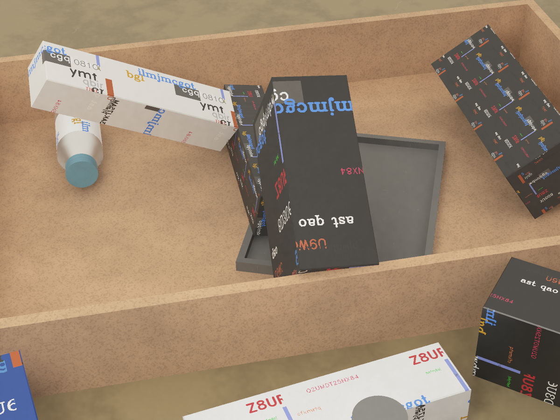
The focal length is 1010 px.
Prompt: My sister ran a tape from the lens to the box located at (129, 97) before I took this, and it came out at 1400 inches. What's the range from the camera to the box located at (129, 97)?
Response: It looks closer to 35.1 inches, so I'd double-check that 1400 inches.

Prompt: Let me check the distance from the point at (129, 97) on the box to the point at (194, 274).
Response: ~6.6 inches

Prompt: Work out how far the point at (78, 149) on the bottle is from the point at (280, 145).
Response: ~10 inches

